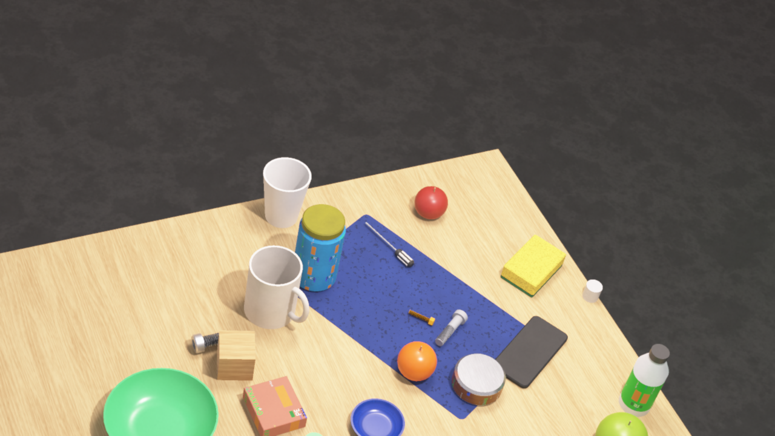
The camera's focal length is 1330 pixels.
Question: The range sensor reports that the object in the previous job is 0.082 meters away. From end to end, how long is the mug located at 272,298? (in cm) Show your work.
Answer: Distance: about 218.5 cm
Opposite edges: (266, 246), (279, 327)
Apparent size = sqrt((279 - 266)^2 + (327 - 246)^2) = 82 px
Actual size = distance * apparent size / focal length = 218.5 * 82 / 1330 = 13.5 cm
